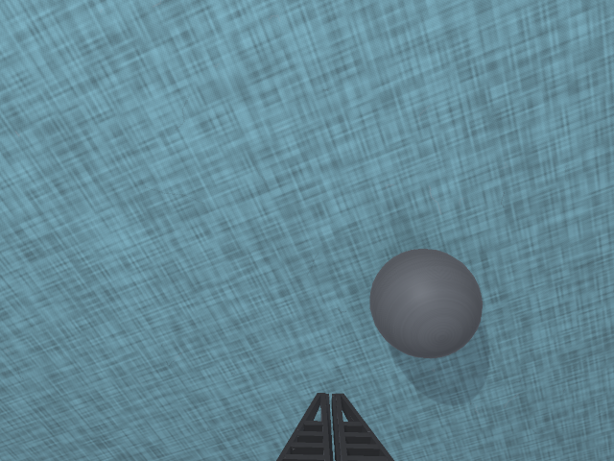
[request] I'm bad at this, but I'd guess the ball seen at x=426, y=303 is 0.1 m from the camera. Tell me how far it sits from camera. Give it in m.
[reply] About 0.205 m
